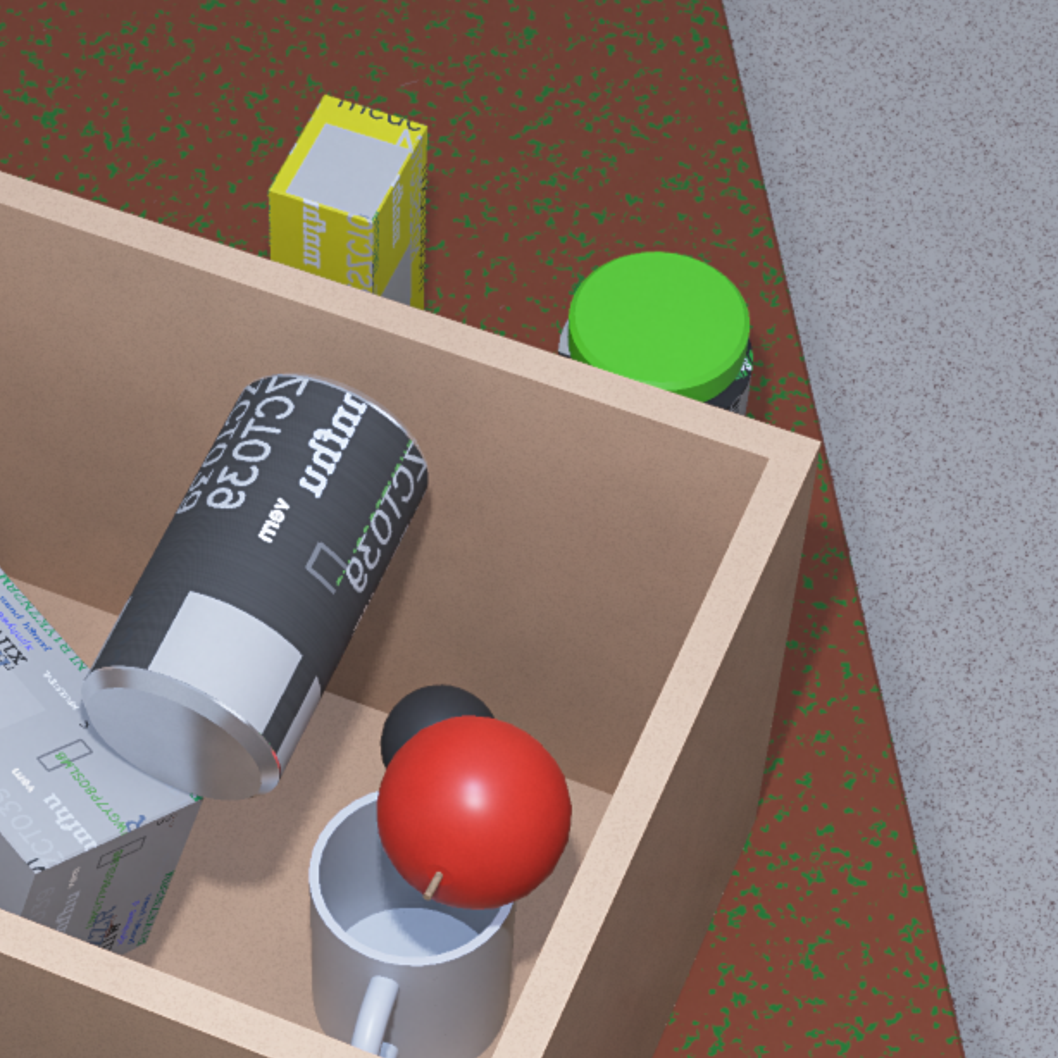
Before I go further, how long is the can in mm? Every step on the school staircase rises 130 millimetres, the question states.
134 millimetres
